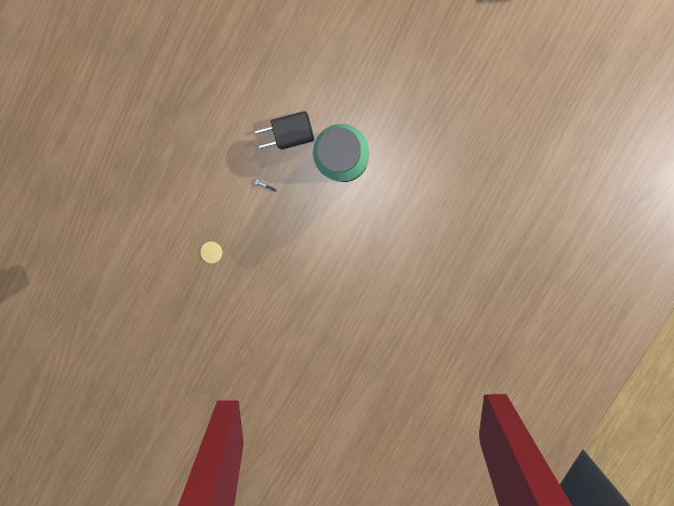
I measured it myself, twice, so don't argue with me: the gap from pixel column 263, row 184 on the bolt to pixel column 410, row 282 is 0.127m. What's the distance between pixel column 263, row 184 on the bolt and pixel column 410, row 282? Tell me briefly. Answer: The answer is 0.127m.
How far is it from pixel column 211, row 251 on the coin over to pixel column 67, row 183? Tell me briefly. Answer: I get 0.117m.
